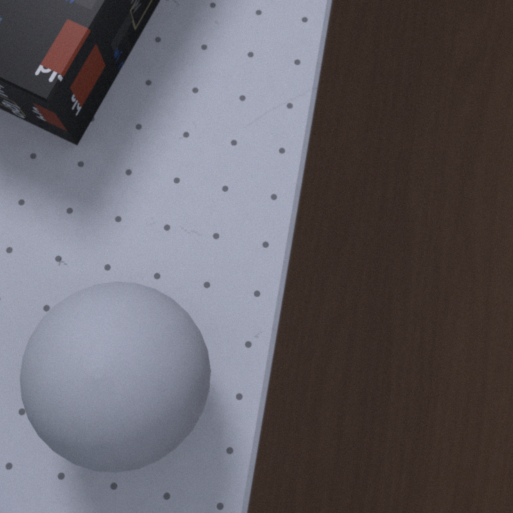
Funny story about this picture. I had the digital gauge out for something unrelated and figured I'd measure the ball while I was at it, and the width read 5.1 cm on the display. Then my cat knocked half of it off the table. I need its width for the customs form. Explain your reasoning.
Actual size = 5.1 cm, as given
Answer: 5.1 cm
